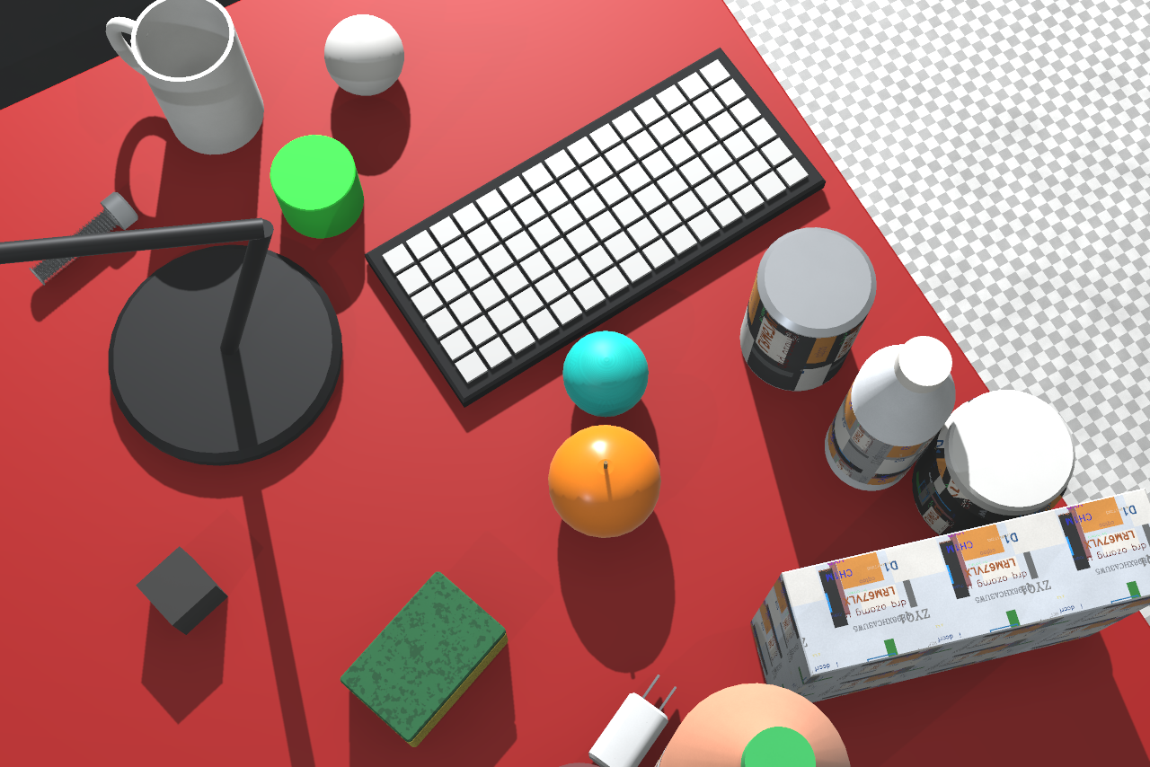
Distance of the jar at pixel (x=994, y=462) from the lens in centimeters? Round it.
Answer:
90 cm
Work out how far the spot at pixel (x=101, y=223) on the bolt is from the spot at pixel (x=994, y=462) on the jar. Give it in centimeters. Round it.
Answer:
62 cm
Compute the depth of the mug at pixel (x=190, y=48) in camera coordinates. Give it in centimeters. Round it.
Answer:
105 cm
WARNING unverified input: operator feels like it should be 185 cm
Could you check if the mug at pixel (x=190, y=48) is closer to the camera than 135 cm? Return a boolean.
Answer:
True
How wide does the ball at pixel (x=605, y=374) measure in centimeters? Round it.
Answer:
6 cm
